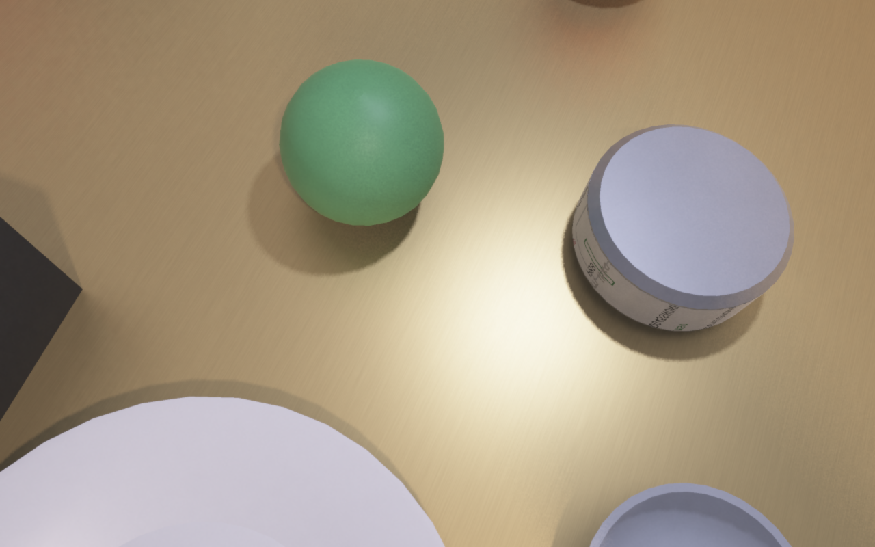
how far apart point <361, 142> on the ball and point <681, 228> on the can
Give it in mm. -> 130 millimeters
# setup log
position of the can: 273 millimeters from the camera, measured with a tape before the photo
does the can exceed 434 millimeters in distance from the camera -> no
